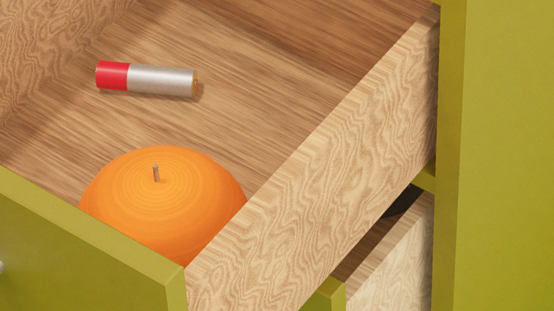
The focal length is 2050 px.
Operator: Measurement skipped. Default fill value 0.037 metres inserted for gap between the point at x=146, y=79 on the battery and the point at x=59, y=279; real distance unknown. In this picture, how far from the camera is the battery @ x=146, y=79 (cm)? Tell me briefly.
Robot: Somewhere near 103.7 cm.
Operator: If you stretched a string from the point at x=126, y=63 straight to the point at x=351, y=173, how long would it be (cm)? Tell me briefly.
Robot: 16.1 cm or so.
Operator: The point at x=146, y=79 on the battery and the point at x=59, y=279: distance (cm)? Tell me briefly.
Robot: Approximately 18.5 cm.
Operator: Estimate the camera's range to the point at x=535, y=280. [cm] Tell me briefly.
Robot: Looks like 117.6 cm.
